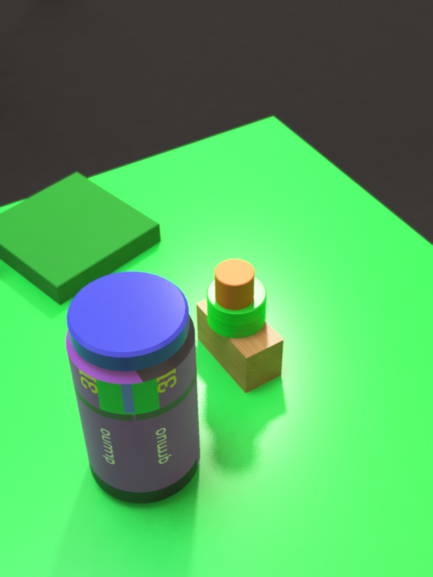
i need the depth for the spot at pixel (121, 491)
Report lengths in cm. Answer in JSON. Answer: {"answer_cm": 51.7}
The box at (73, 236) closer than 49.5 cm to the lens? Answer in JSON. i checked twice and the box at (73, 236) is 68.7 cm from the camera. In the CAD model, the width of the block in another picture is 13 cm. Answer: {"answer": false}
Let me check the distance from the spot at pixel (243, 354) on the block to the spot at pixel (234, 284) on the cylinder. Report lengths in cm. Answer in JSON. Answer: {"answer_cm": 5.3}
